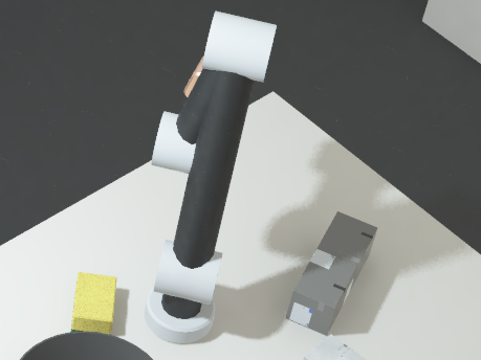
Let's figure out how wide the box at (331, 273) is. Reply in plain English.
Roughly 0.08 metres.

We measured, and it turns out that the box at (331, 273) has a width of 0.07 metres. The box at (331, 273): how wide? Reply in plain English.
0.07 metres wide.

